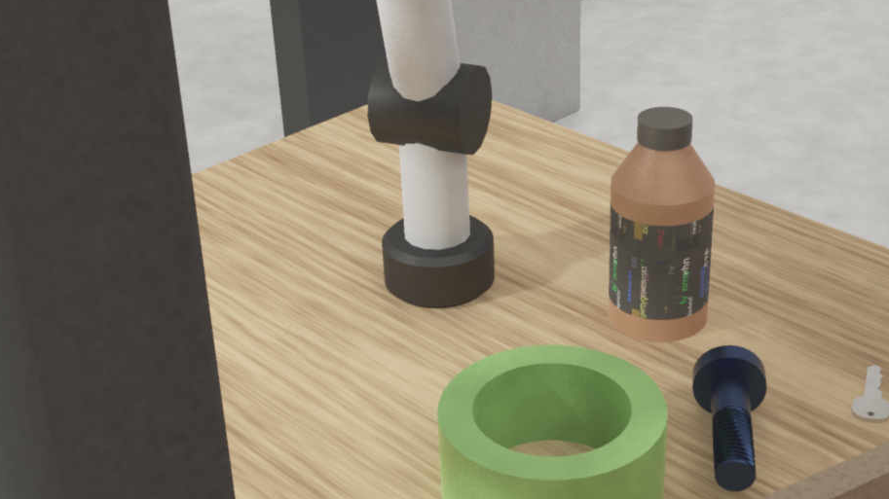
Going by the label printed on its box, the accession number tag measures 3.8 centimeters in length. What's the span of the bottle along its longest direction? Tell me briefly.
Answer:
Maybe 13.4 centimeters.
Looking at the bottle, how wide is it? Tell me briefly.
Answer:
Looks like 5.6 centimeters.
